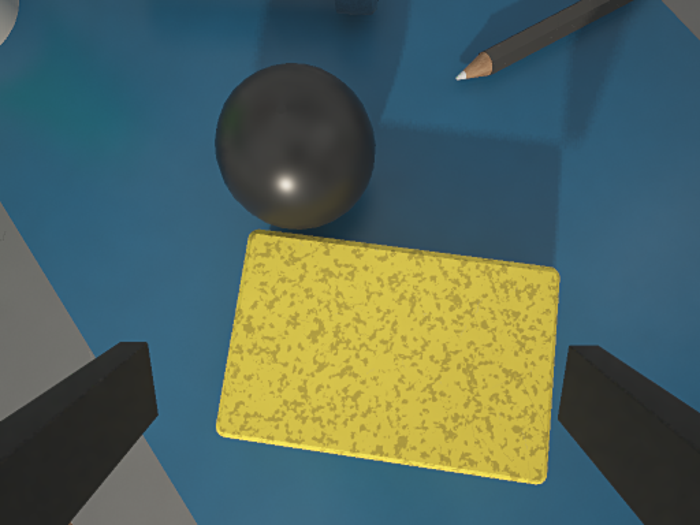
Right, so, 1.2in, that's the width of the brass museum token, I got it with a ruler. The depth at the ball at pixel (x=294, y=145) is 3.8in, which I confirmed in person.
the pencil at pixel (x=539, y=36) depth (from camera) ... 5.6in.
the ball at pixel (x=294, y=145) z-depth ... 3.8in.
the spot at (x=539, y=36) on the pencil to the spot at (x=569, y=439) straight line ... 6.1in.
